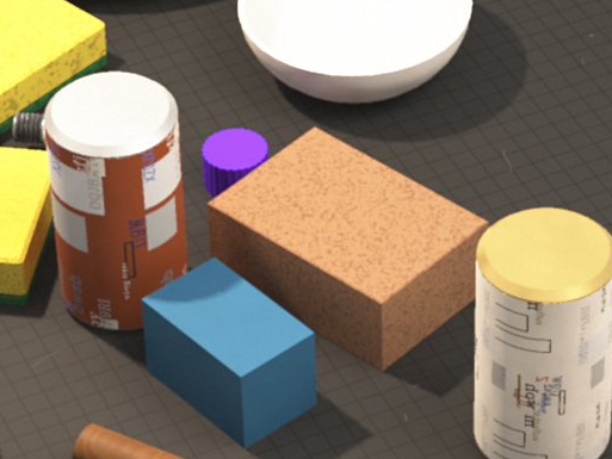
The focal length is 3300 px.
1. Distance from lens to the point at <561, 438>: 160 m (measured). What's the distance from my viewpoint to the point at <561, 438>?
It looks closer to 157 cm, so I'd double-check that 160 m.
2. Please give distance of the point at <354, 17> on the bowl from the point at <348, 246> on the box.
25 cm
